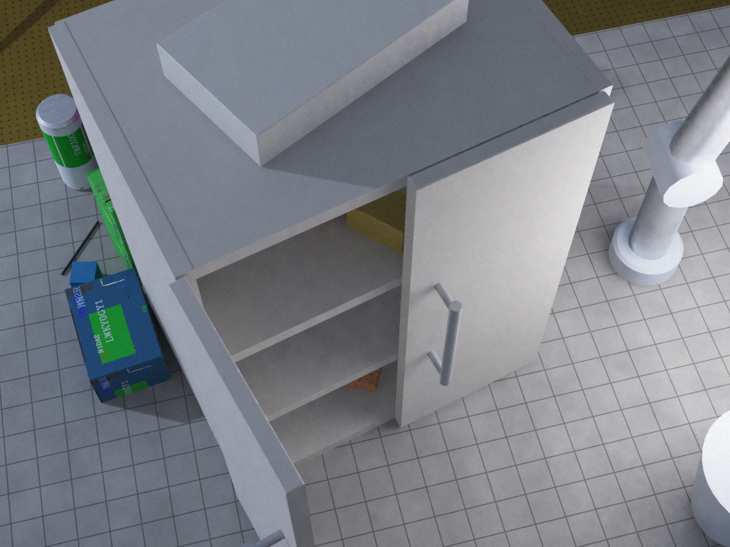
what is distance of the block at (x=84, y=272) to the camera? 127.2 cm.
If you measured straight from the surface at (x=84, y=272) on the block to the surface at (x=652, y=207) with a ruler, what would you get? 66.4 cm.
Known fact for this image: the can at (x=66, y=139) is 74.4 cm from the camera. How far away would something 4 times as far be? 297.6 cm.
